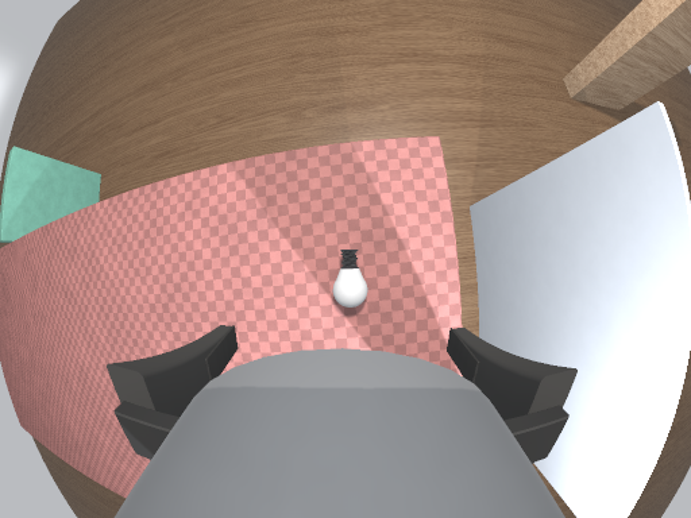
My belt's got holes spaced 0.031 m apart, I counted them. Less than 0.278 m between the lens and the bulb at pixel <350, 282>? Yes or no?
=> No.
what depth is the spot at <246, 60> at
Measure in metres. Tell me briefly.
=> It's roughly 1.238 m from the lens.
